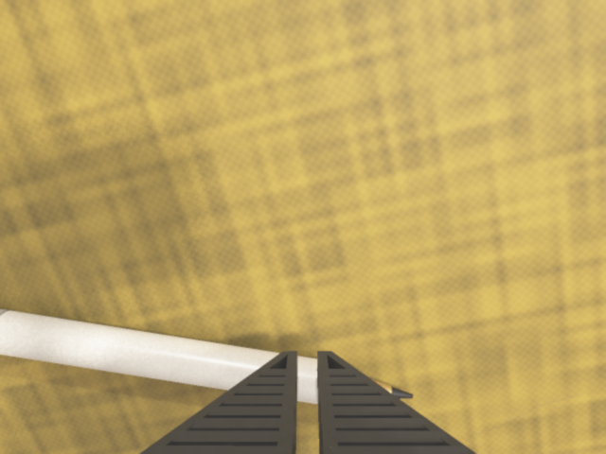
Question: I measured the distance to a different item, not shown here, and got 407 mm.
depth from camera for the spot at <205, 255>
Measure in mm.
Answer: Roughly 125 millimetres

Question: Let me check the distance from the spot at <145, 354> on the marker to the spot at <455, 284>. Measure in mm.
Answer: Roughly 91 millimetres

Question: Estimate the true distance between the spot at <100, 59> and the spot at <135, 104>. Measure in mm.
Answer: Roughly 13 millimetres

